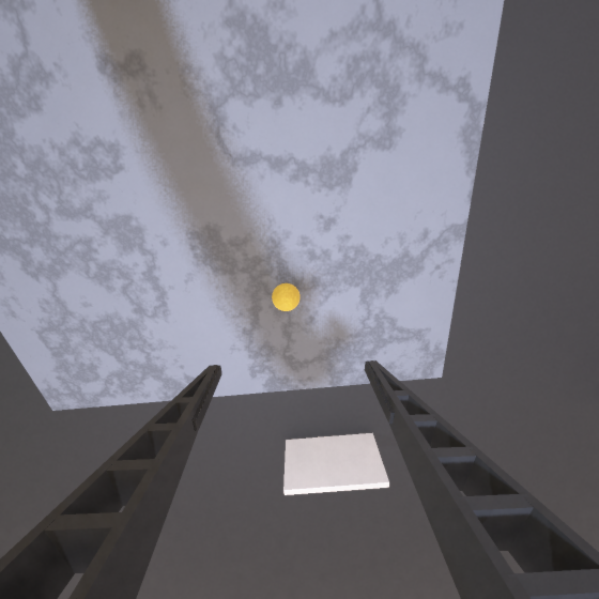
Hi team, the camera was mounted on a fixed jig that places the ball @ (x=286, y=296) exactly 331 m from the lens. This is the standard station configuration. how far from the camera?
It looks closer to 331 millimeters, so I'd double-check that 331 m.
